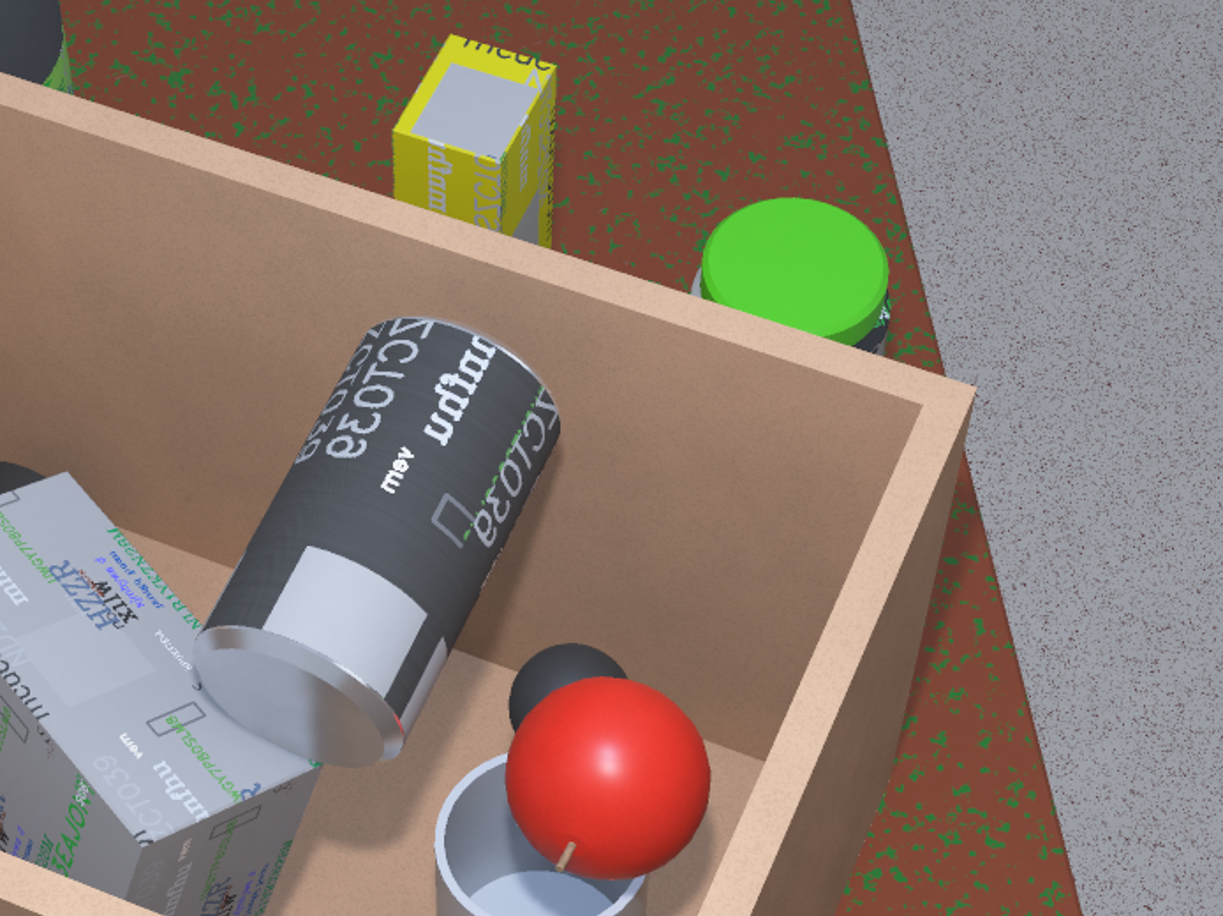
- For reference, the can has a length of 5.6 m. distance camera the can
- Around 0.809 m.
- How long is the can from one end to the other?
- I think there's been a mix-up: it looks like 0.133 m, not 5.6 m.
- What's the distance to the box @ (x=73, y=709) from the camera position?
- Around 0.836 m.
